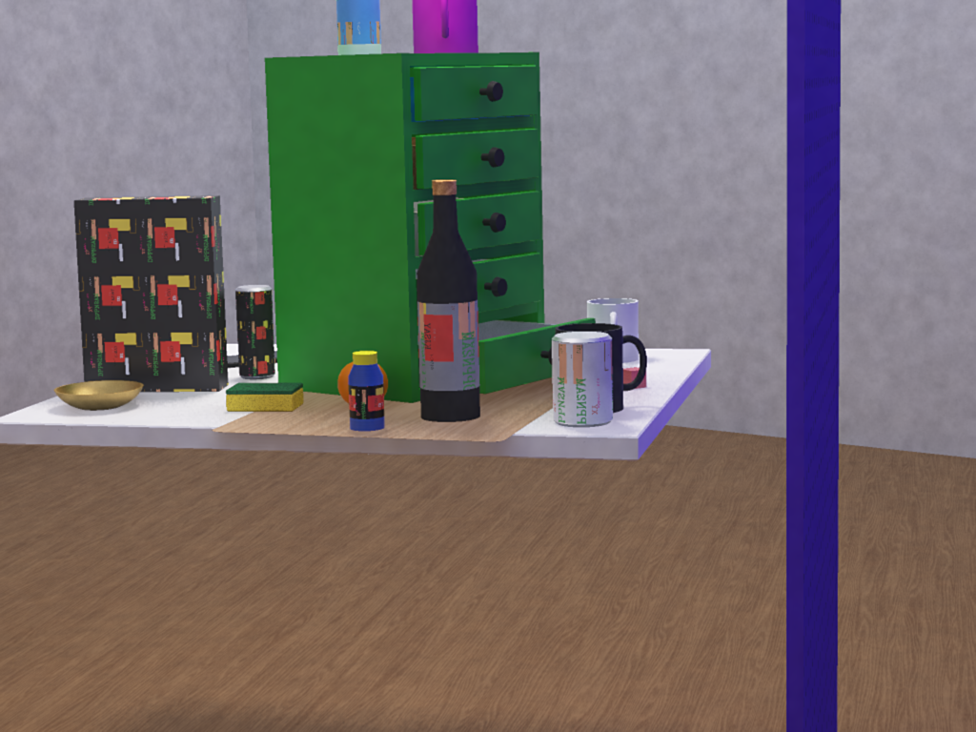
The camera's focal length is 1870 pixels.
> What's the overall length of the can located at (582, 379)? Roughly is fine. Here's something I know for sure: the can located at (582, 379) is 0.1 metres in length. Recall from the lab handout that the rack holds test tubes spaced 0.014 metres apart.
0.1 metres
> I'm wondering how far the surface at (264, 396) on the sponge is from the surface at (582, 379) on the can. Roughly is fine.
about 0.4 metres
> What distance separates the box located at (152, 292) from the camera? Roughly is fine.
about 2.2 metres
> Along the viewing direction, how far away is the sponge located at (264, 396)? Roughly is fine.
about 2.1 metres
